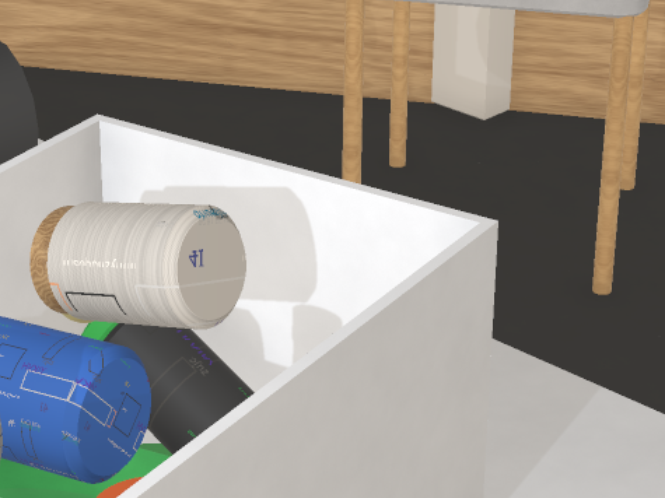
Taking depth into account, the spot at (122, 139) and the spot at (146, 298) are 20.7cm apart.
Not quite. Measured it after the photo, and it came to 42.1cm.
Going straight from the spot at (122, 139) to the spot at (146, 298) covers 42.1cm.
